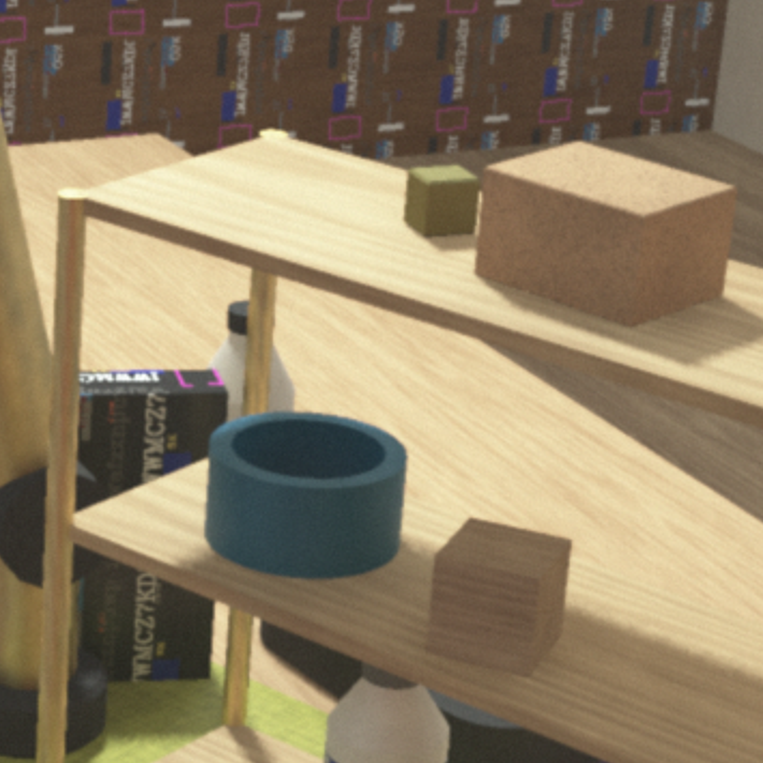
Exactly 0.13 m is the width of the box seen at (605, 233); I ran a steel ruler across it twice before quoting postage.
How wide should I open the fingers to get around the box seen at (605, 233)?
0.13 m.
